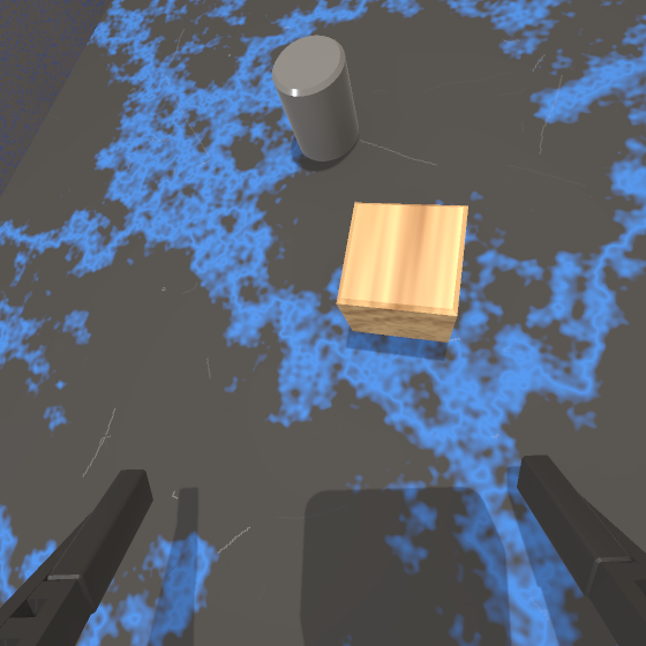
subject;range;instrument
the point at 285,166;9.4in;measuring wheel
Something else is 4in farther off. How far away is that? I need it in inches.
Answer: 13.4in
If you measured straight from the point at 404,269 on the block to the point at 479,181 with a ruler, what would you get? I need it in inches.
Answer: 3.7in
